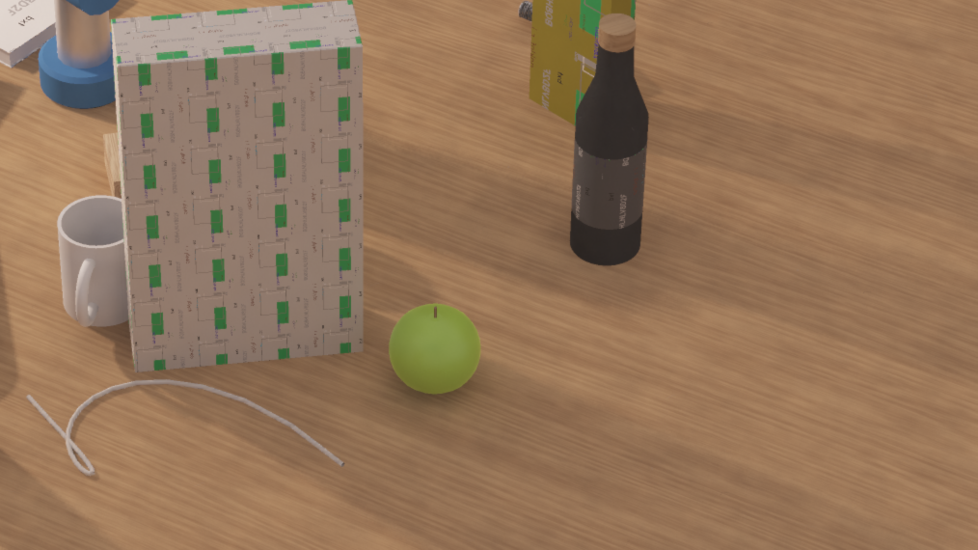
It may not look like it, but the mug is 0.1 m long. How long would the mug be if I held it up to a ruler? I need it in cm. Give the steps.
Real size ≈ 10.0 cm (your figure)
So the length is 10.0 cm.
